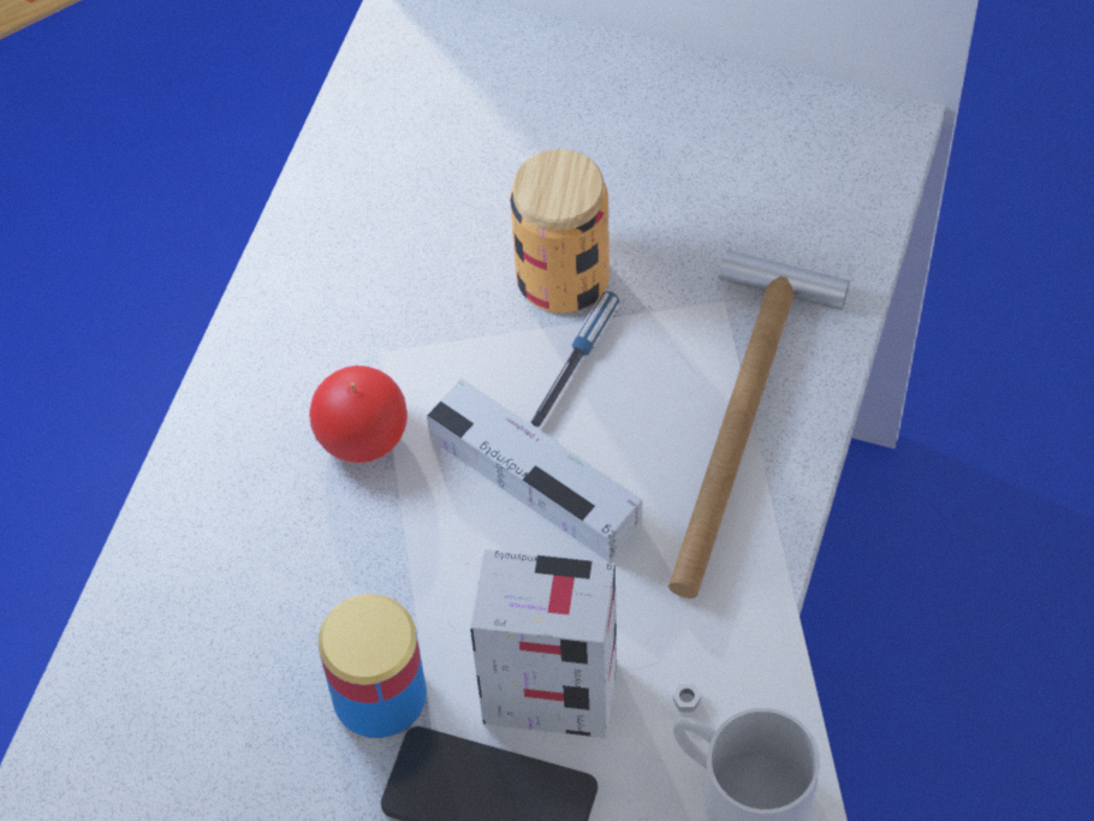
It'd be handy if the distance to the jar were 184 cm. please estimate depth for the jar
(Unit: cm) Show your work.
True span ≈ 8.0 cm
Endpoints: (512, 233), (608, 228)
Span in the image = √((608 - 512)² + (233 - 228)²) = 96 px
Focal length ≈ 2380 px
Depth = focal length · true span / span in the image = 2380 · 8.0 / 96 = 198.3 cm
